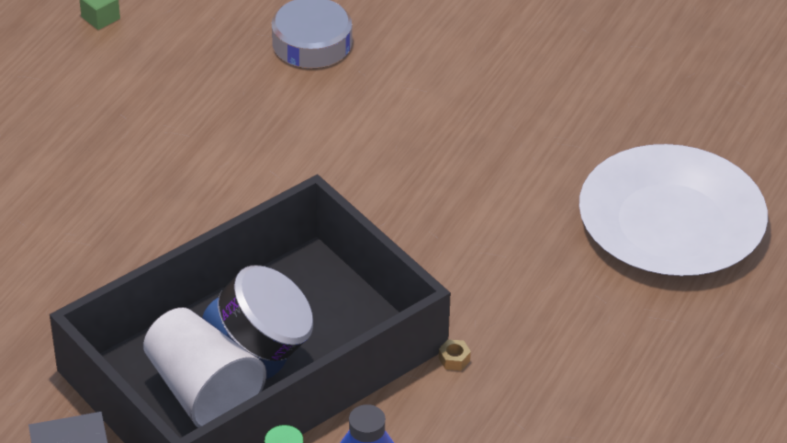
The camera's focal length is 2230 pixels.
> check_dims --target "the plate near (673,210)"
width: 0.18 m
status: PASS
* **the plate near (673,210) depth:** 2.17 m
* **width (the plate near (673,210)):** 0.18 m
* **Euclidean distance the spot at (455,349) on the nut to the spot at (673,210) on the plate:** 0.29 m
